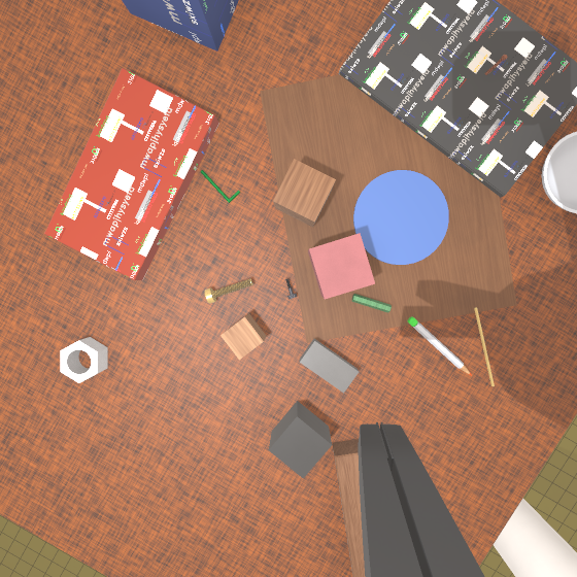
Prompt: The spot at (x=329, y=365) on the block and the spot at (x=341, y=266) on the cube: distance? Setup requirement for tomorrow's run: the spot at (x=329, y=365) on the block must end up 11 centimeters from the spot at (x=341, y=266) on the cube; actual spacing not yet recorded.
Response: 10.5 centimeters

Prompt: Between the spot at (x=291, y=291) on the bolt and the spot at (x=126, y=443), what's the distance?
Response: 24.4 centimeters

